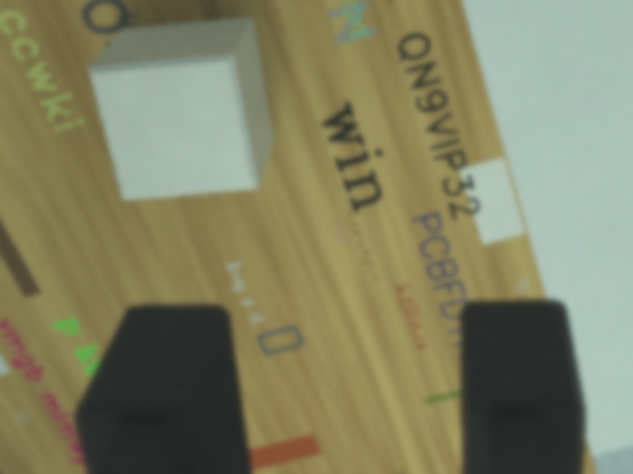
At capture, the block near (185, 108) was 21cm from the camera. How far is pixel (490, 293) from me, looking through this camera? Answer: 25cm
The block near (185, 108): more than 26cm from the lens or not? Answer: no
